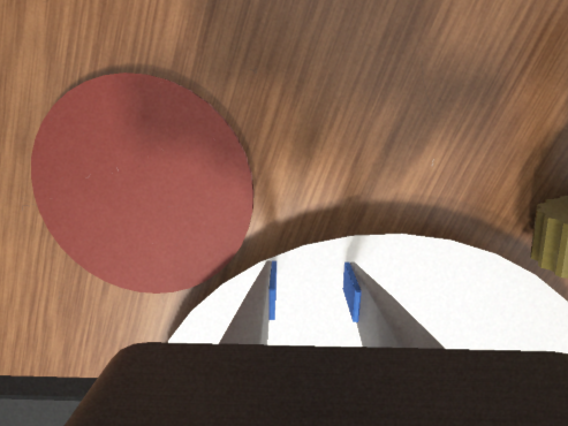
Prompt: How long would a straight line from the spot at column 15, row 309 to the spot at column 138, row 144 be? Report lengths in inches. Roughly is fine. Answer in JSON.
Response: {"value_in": 4}

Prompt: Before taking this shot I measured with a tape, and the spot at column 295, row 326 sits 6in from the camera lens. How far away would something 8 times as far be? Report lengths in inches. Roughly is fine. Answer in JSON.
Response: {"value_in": 48}

